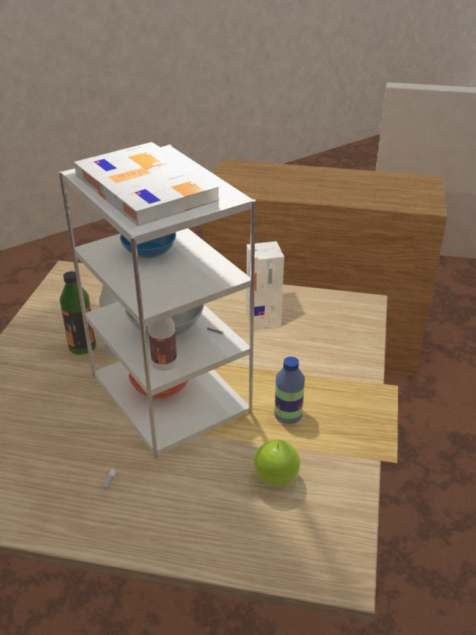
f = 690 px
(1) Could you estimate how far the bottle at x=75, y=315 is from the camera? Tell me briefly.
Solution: Depth: 1.49 m.
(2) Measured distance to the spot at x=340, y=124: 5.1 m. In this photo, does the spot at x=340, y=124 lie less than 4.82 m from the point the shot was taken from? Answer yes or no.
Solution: no
